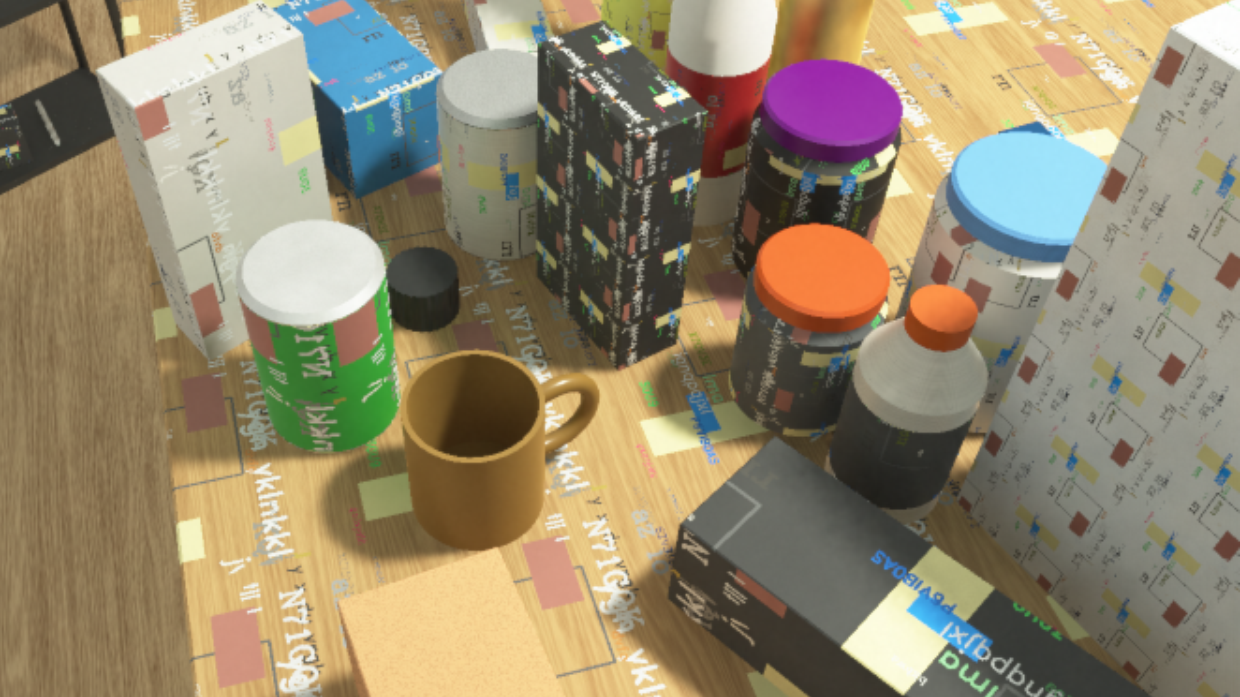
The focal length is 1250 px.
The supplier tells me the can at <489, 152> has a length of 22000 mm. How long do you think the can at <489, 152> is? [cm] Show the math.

22000 mm can't be right, so I'll go by the picture.
Depth: about 74.7 cm
Endpoints: (487, 51), (487, 259)
Size in the image = 259 - 51 = 208 px
True size = depth * size in the image / focal length = 74.7 * 208 / 1250 = 12.4 cm
